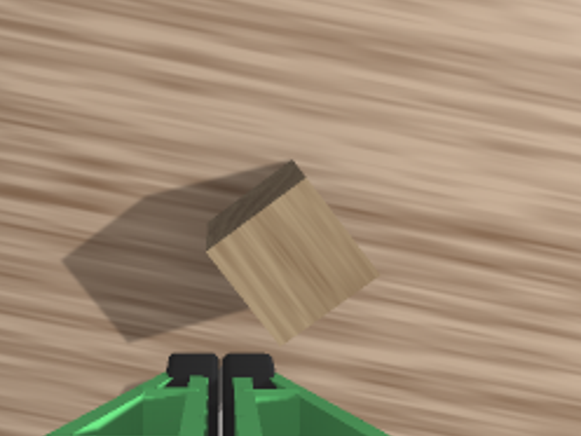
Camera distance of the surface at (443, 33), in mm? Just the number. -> 252
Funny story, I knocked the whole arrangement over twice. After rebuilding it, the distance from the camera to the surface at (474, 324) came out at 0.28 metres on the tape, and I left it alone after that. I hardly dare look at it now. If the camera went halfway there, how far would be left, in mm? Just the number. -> 140
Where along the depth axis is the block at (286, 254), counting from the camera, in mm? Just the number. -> 223
